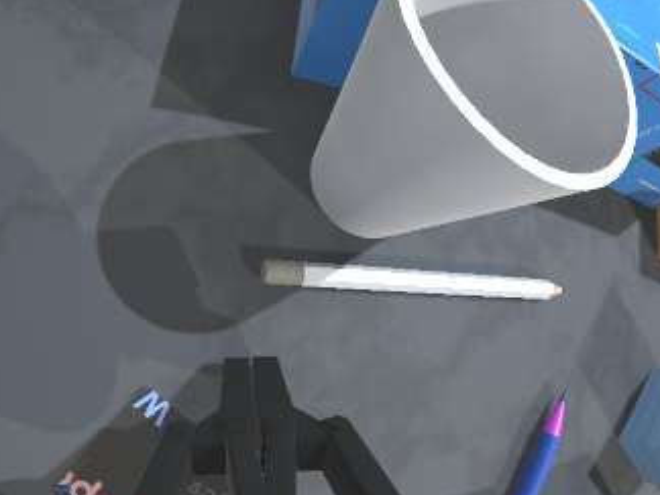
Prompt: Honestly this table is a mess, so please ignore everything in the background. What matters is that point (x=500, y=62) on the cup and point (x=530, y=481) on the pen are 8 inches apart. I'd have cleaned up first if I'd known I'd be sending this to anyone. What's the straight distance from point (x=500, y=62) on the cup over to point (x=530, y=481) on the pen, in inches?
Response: 8 inches

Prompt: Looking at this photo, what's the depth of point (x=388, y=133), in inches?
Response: 5 inches

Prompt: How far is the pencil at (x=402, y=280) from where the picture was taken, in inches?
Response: 8.4 inches

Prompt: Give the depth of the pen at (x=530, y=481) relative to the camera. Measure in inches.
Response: 8.6 inches

